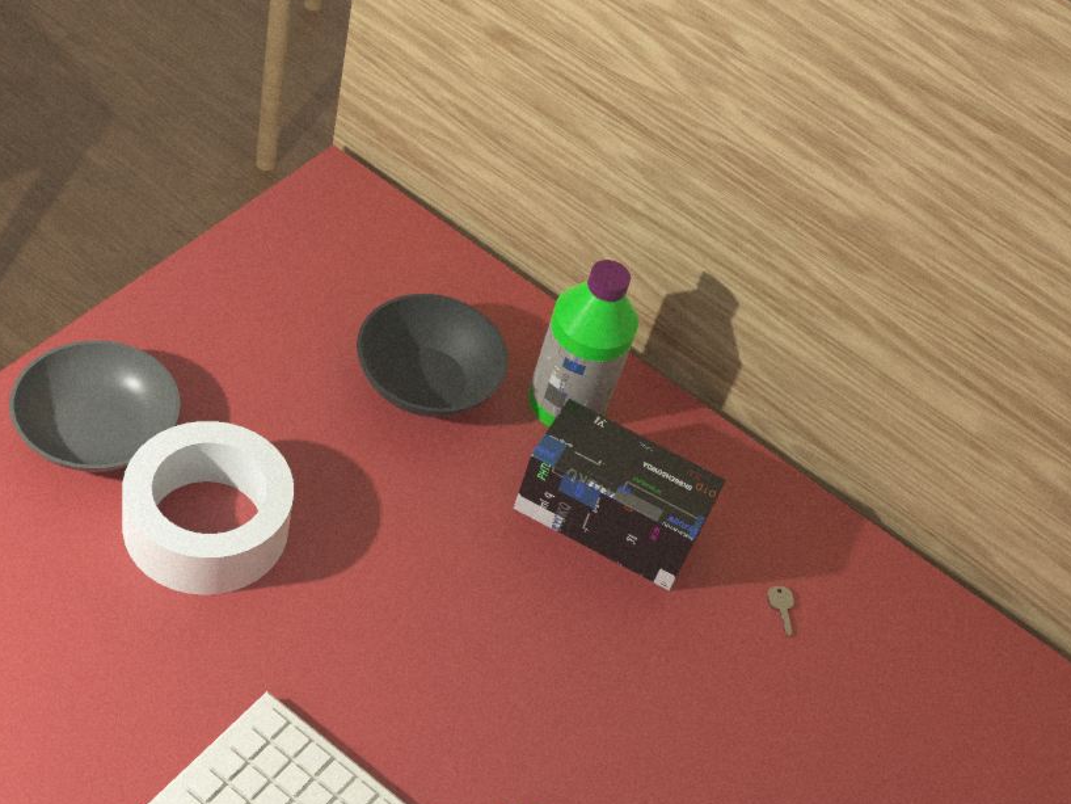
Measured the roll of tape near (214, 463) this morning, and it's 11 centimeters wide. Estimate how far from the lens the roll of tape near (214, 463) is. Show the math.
Real span ~ 11.0 cm (given)
Edges: (123, 507), (291, 507)
Apparent span = 291 - 123 = 168 px
Focal length ~ 1580 px
Distance from the camera = focal length * real span / apparent span = 1580 * 11.0 / 168 = 103.5 cm
